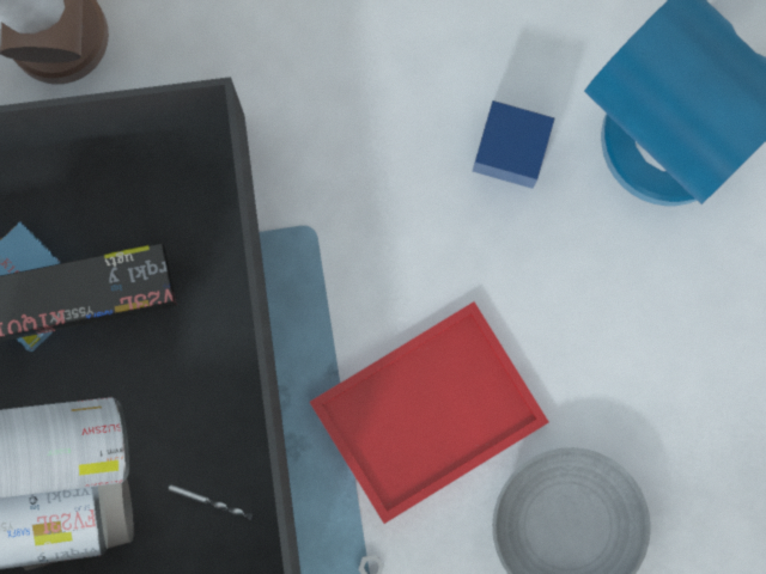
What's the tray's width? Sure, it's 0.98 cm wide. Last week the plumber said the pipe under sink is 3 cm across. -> Roughly 16 cm. The 0.98 cm figure must have the wrong number or unit.
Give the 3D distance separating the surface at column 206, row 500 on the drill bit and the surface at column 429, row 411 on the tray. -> They're about 20 cm apart.
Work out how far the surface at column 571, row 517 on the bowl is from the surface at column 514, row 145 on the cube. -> I'd say 31 cm.
